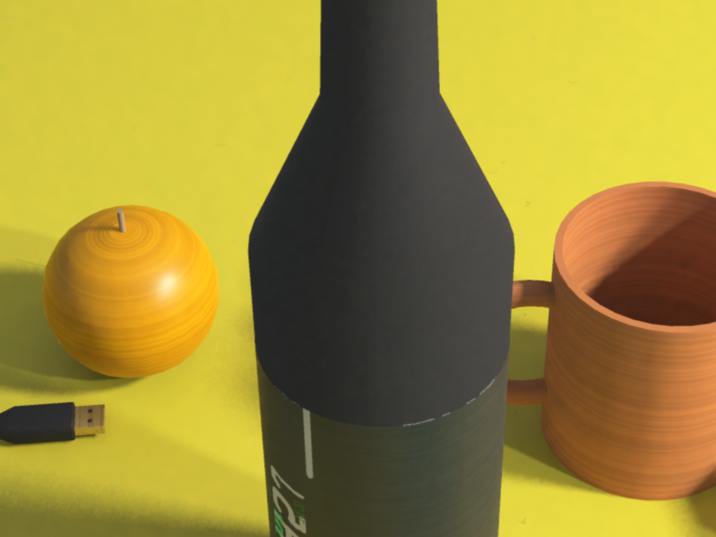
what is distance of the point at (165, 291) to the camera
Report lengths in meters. 0.679 meters
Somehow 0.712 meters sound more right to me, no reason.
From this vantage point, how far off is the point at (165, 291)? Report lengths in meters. 0.679 meters
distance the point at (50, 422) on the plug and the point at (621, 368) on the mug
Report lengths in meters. 0.225 meters
